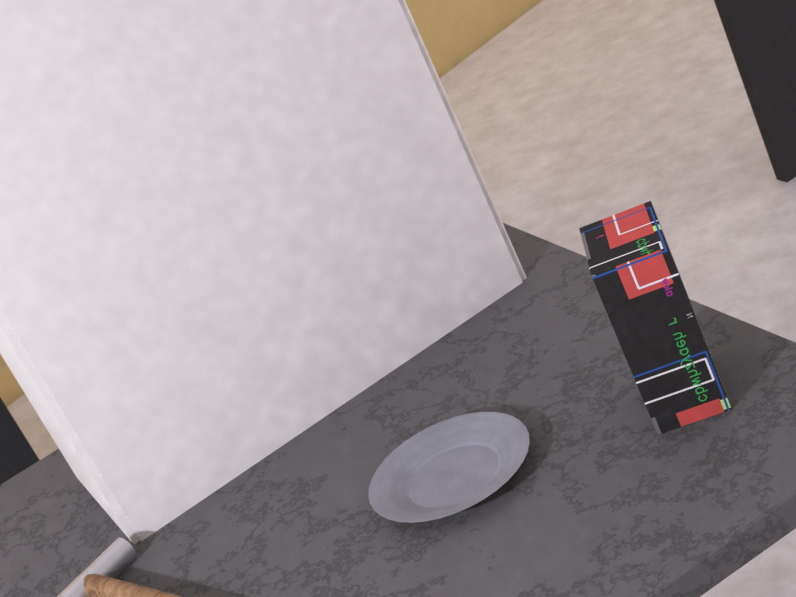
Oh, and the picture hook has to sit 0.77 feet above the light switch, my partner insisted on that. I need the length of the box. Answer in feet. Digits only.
0.6
